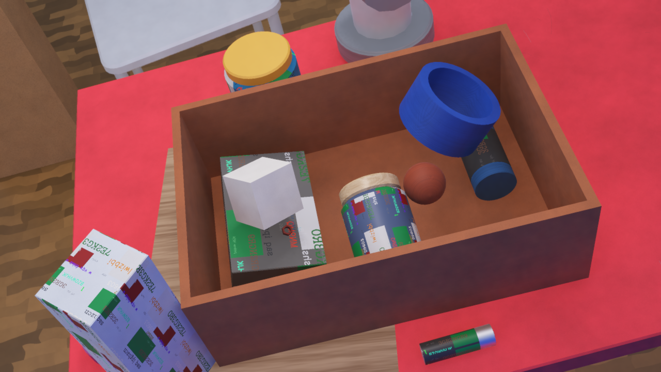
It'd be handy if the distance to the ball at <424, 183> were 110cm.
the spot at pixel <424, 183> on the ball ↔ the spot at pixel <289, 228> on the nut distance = 14.9cm
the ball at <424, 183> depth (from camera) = 73.2cm
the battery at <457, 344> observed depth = 70.3cm
